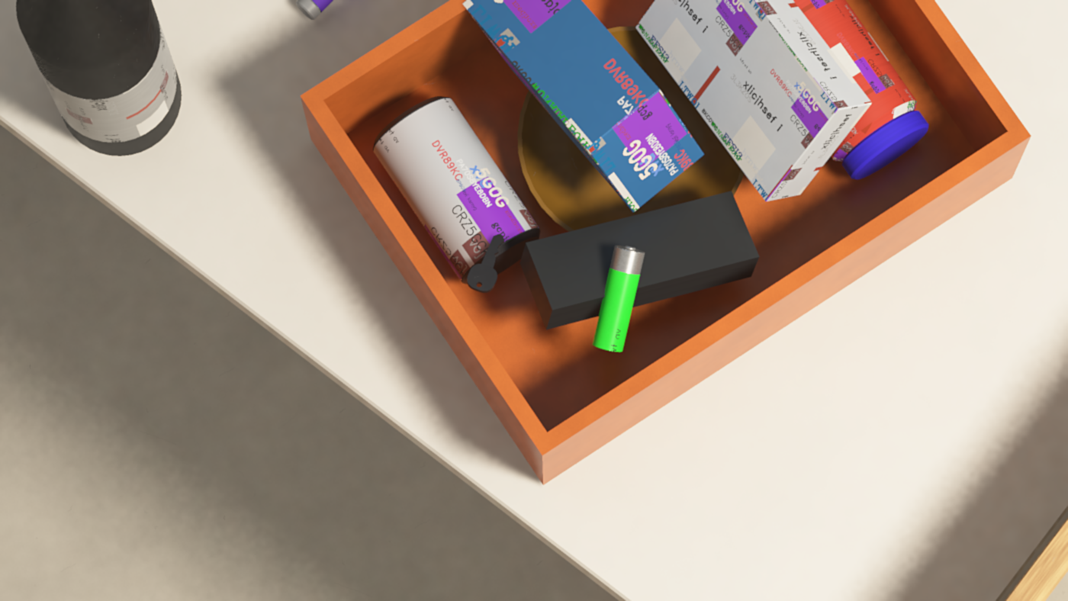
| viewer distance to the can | 9.2 feet |
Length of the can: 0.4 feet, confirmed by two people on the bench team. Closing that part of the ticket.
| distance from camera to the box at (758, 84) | 8.5 feet |
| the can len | 0.4 feet |
